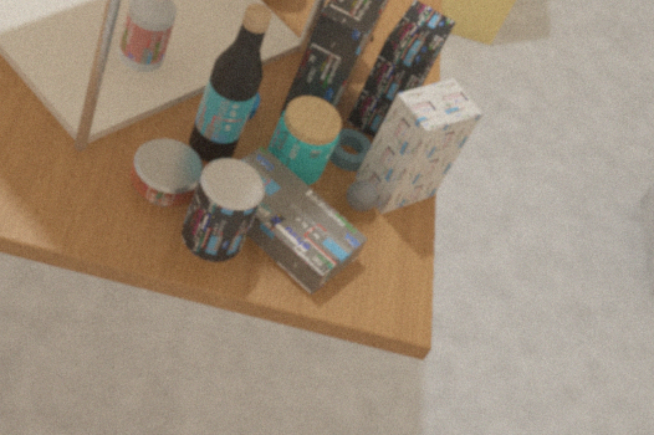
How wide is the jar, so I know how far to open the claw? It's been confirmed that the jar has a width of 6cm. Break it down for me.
Real size ≈ 6.0 cm (given)
No estimate is needed, so the answer is 6.0 cm.
